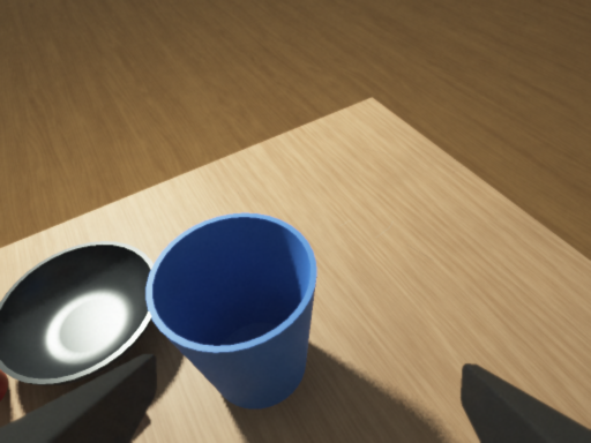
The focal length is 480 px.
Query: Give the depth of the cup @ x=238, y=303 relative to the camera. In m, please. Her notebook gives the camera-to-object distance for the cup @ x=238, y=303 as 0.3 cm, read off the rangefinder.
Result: Roughly 0.301 meters. The 0.3 cm figure must have the wrong number or unit.
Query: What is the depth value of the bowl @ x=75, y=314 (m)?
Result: about 0.334 meters
